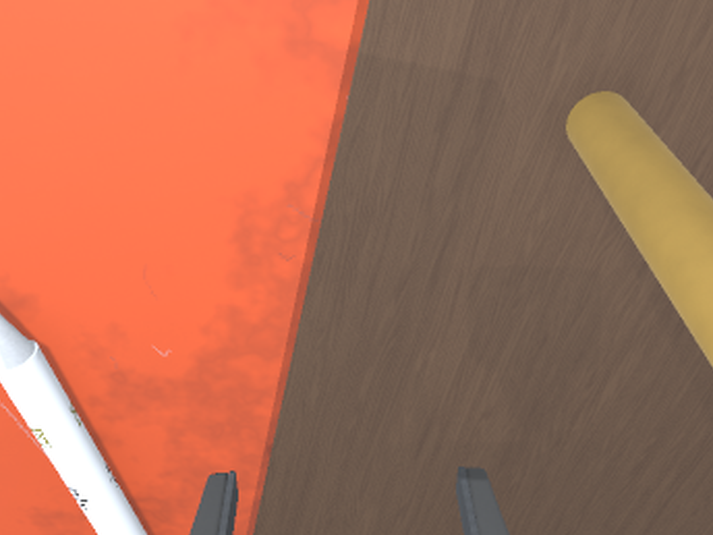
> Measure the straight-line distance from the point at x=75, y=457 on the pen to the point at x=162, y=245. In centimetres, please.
Approximately 5.9 centimeters.
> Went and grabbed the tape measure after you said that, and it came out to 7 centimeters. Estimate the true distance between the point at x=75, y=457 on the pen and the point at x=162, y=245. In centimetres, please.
7 centimeters
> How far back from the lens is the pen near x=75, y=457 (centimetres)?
Depth: 19.3 centimeters.
